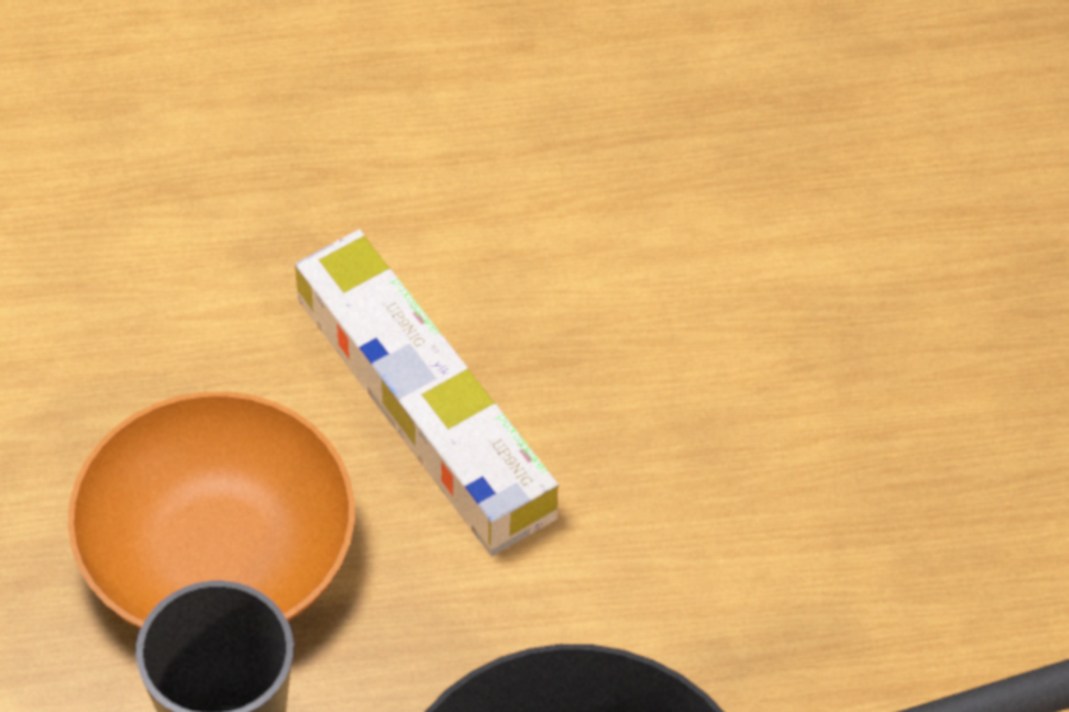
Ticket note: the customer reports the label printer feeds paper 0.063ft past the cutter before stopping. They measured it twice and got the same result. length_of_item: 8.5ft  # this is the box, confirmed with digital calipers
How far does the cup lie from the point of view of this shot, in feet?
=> 4.9ft
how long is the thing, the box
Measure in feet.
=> That 8.5ft doesn't fit this picture. I'd estimate 0.6ft.
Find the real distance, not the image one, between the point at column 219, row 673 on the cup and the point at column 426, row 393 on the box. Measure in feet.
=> 0.6ft
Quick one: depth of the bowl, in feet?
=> 5.1ft
